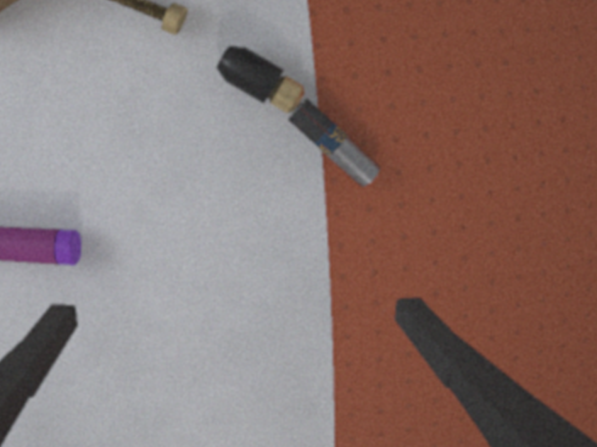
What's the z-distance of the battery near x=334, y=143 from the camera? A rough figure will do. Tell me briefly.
Close to 25 cm.

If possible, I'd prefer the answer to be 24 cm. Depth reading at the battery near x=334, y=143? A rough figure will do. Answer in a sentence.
I'd estimate 25 cm.

